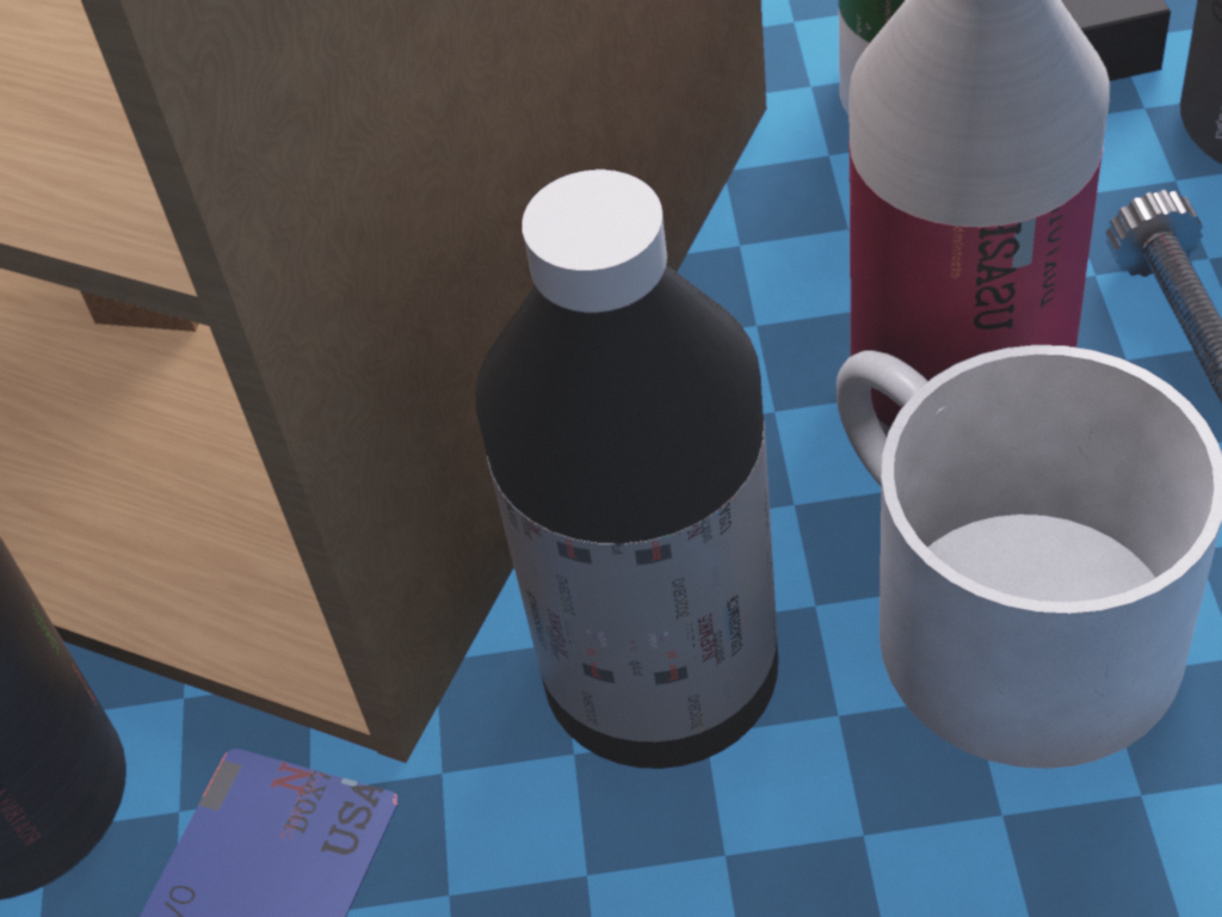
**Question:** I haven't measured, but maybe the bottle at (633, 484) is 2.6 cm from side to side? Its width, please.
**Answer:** ~6.5 cm

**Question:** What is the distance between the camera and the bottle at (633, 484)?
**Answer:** ~42.9 cm

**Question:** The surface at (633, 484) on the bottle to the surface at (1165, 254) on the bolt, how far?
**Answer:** ~25 cm

